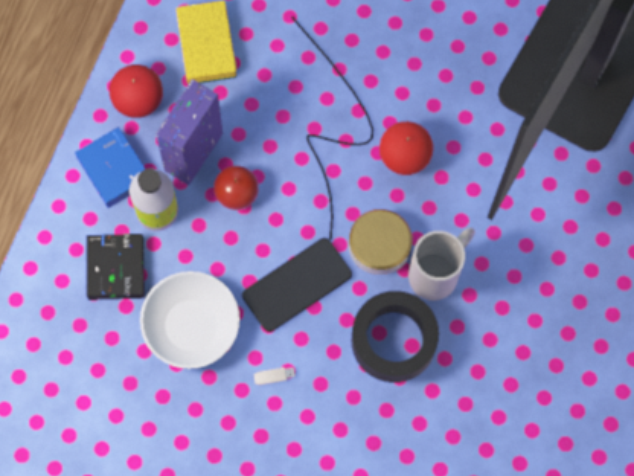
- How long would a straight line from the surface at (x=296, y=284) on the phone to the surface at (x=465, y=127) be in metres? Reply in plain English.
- My estimate is 0.32 meters.
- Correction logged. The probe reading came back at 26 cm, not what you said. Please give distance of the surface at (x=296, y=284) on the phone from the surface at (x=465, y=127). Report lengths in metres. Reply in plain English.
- According to the information above, 0.26 meters.
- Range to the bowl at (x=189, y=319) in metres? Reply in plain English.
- Depth: 1.95 meters.
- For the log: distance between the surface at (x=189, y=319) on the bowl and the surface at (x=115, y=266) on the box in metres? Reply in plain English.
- I get 0.1 meters.
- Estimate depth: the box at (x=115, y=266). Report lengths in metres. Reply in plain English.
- That's 1.95 meters.
